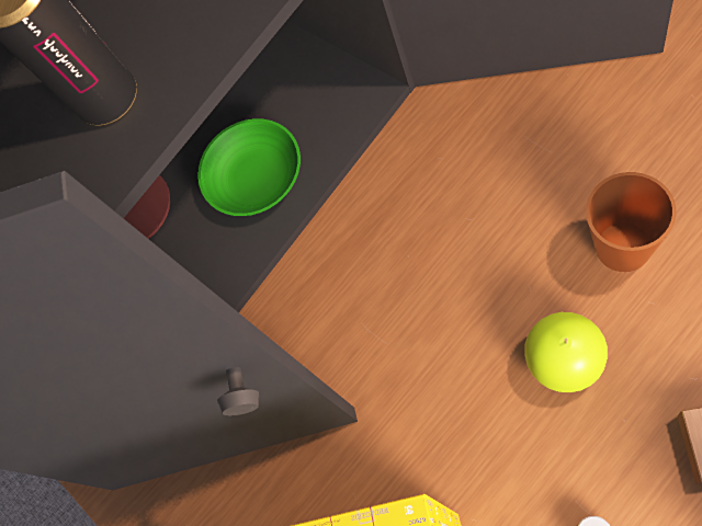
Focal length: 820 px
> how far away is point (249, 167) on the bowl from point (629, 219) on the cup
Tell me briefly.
Close to 39.2 cm.
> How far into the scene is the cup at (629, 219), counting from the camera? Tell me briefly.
Roughly 77.7 cm.
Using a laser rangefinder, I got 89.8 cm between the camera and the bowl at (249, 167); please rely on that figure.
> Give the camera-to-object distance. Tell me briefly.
According to the information above, 89.8 cm.
